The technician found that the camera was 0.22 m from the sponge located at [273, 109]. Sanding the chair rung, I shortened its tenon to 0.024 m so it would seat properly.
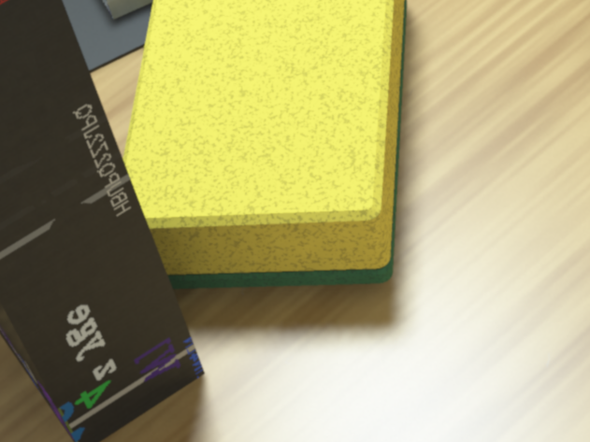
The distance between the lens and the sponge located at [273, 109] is 0.22 m.
